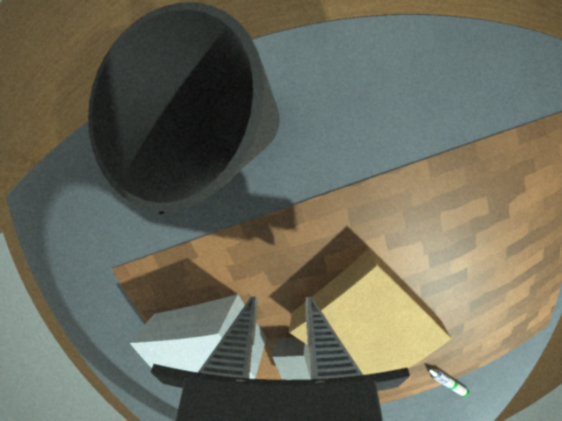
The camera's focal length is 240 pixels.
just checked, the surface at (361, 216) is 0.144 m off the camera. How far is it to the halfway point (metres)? 0.072 m
